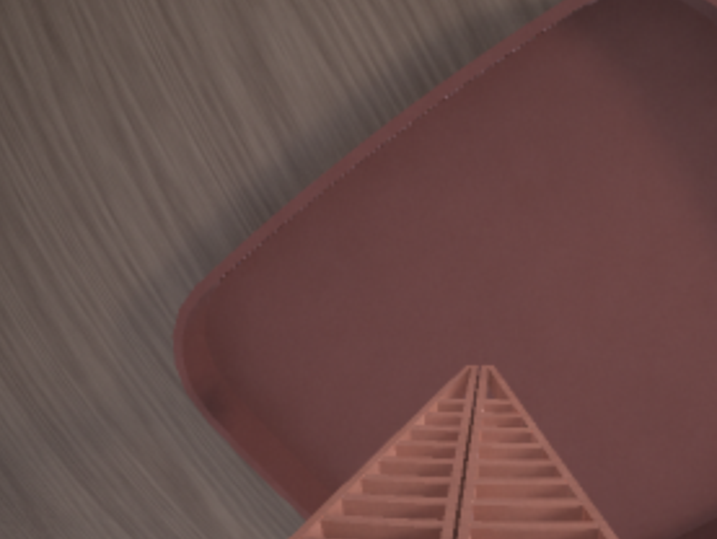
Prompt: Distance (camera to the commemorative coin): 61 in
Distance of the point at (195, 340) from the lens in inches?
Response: About 9.7 in

